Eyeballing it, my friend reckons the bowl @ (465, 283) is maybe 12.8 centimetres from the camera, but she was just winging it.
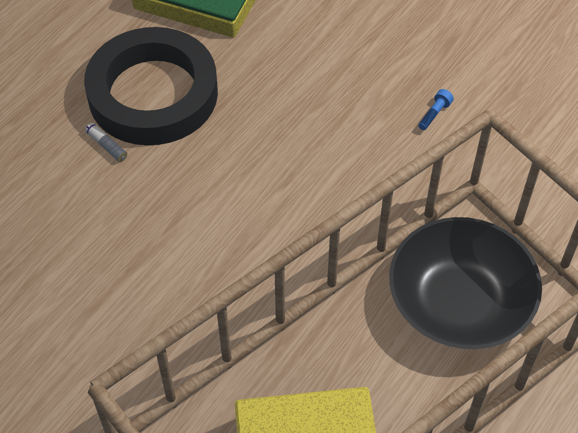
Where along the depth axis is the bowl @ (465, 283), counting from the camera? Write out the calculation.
True span ~ 11.4 cm
Edge pixels: (392, 259), (538, 307)
Span in pixels = sqrt((538 - 392)**2 + (307 - 259)**2) = 154 px
Focal length ~ 1110 px
Depth = focal length * true span / span in pixels = 1110 * 11.4 / 154 = 82.2 cm
